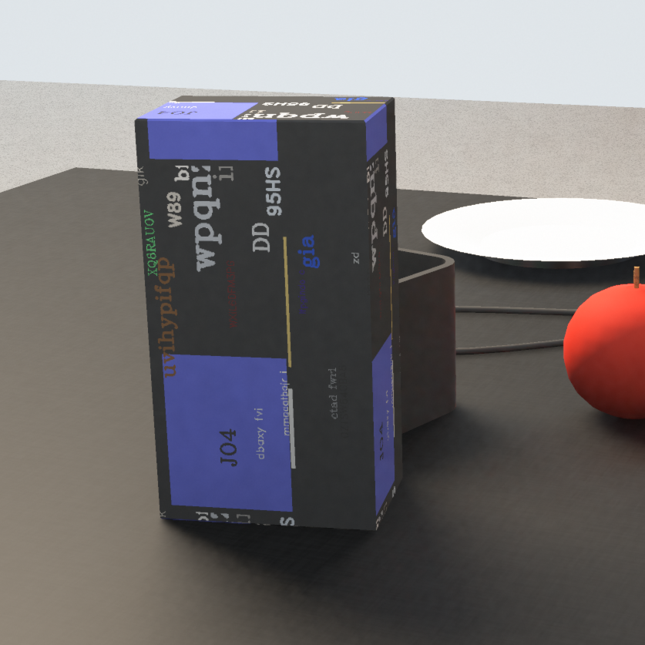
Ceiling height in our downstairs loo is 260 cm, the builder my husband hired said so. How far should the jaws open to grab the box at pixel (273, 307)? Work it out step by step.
Distance from the camera: about 69.8 cm
Endpoints: (147, 316), (398, 311)
Apparent span = sqrt((398 - 147)^2 + (316 - 311)^2) = 251 px
Focal length: about 1690 px
Real span = distance from the camera * apparent span / focal length = 69.8 * 251 / 1690 = 10.4 cm
